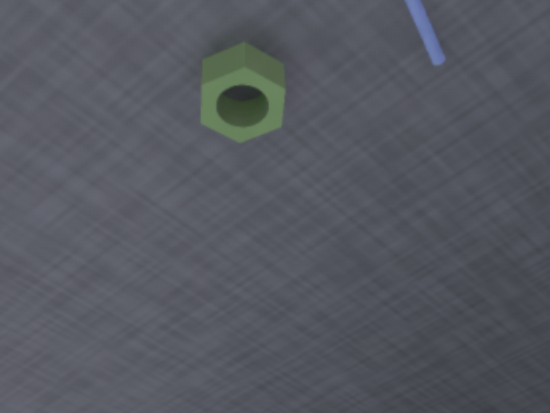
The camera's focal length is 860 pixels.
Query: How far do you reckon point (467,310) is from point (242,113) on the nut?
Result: 18.4 centimetres
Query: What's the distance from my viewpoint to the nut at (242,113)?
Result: 35.2 centimetres
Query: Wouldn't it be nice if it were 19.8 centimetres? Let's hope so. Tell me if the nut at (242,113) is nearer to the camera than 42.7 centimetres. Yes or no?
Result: yes
